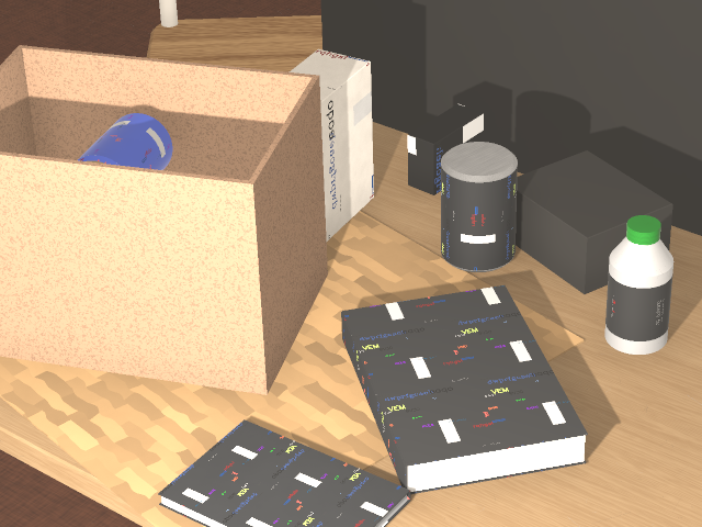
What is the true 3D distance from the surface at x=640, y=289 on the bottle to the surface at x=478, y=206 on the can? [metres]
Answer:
0.19 metres
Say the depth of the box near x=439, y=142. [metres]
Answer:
1.89 metres
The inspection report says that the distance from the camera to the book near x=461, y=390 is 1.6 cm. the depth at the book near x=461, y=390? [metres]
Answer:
That 1.6 cm doesn't fit this picture. I'd estimate 1.58 metres.
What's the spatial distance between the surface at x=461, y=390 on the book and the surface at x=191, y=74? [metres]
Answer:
0.4 metres
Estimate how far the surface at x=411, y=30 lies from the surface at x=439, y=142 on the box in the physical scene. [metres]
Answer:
0.27 metres
